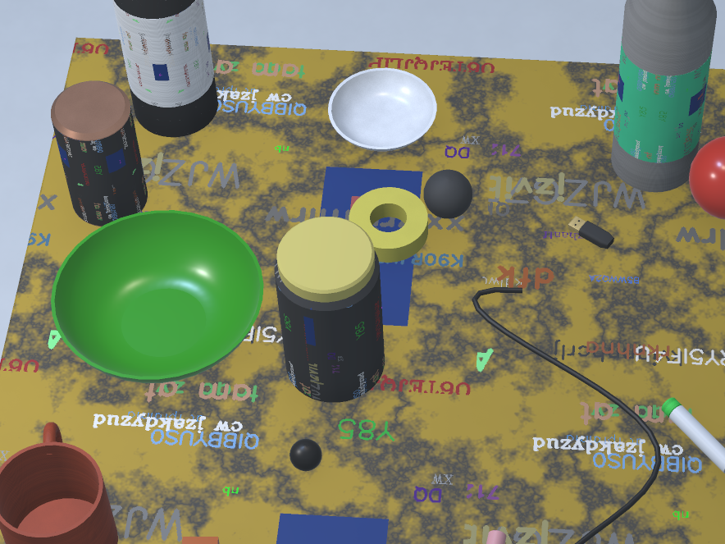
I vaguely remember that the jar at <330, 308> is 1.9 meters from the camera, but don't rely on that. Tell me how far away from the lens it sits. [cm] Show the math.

Real size: about 8.0 cm
Edges: (279, 315), (380, 303)
Size in pixels = sqrt((380 - 279)^2 + (315 - 303)^2) = 102 px
Focal length: about 2070 px
Distance from the camera = focal length * real size / size in pixels = 2070 * 8.0 / 102 = 162.4 cm
